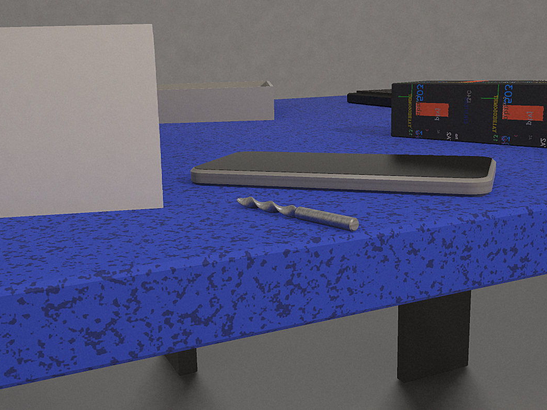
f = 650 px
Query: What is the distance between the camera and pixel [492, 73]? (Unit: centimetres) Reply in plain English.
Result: Estimated at 390.6 cm.
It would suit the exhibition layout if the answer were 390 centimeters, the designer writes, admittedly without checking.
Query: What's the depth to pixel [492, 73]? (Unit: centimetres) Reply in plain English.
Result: Around 390.6 cm.
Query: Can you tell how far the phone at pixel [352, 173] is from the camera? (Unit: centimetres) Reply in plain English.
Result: I'd estimate 29.9 cm.
